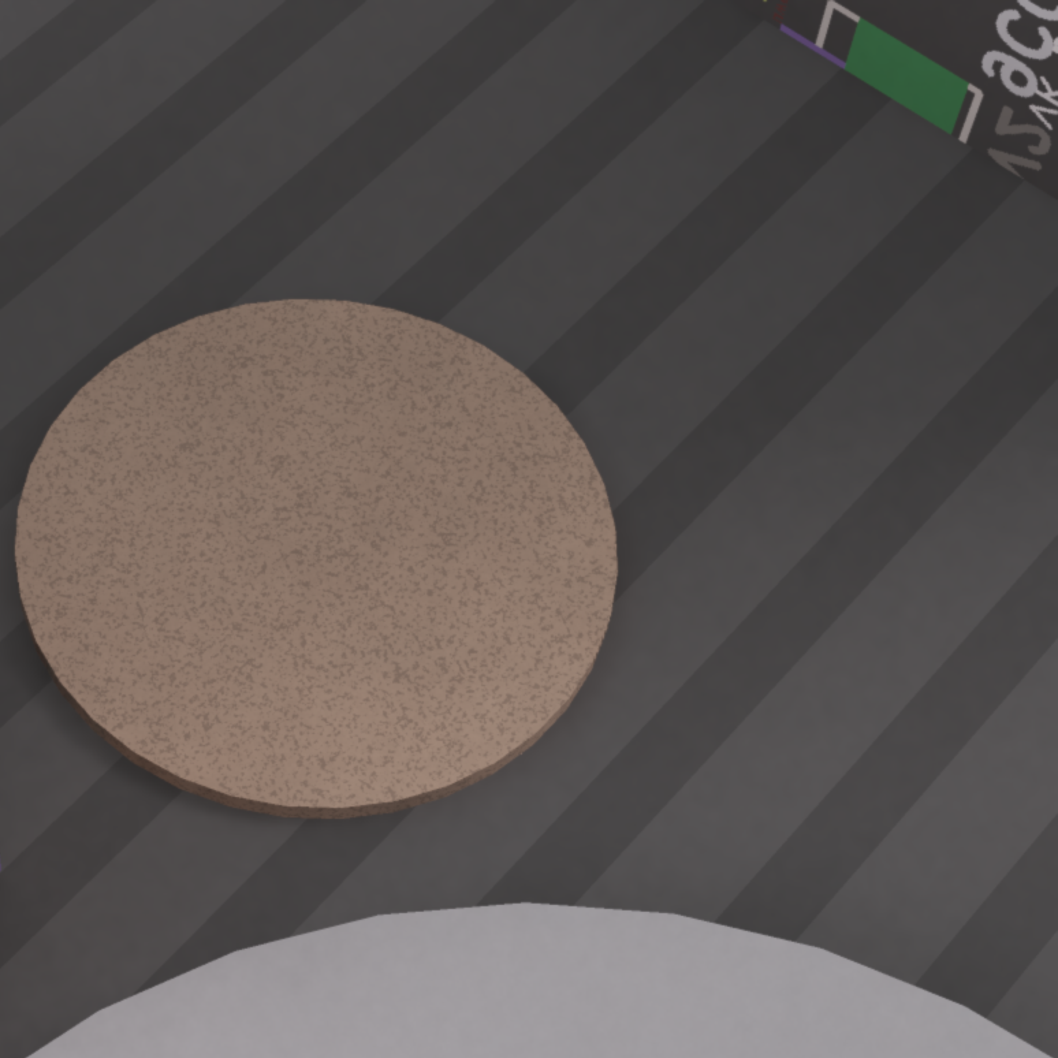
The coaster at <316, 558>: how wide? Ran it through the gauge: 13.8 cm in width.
13.8 cm

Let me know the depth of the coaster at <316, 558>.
The camera is 65.1 cm from the coaster at <316, 558>.

